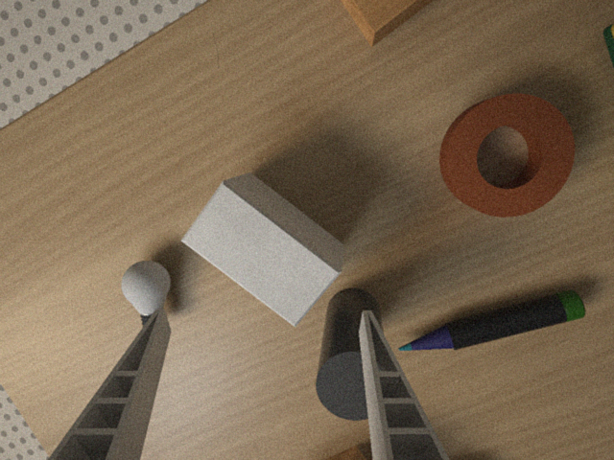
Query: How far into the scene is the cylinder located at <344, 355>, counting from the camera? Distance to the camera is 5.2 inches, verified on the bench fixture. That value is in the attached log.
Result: 5.2 inches.
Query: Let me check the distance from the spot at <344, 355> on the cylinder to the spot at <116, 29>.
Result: About 32 inches.
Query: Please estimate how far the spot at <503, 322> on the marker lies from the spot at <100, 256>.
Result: About 7.1 inches.
